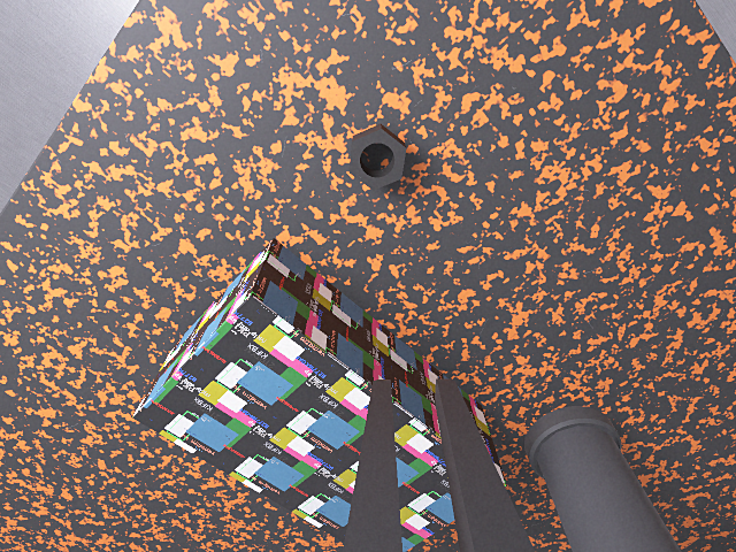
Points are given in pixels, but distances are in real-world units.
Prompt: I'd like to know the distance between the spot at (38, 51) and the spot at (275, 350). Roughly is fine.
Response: Roughly 101cm.

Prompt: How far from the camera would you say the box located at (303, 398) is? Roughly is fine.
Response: Roughly 35cm.

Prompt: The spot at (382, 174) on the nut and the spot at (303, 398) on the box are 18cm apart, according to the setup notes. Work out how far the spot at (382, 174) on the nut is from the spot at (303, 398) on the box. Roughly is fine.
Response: 18cm.

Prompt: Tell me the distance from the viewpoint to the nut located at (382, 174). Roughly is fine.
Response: Roughly 37cm.

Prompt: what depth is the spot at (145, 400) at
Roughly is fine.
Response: Roughly 38cm.

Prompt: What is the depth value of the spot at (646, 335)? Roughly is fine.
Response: Roughly 46cm.

